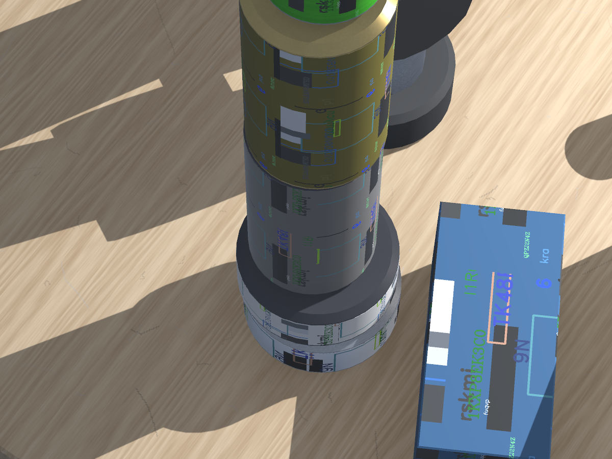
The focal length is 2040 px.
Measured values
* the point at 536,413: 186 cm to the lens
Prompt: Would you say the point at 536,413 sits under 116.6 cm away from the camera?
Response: nope

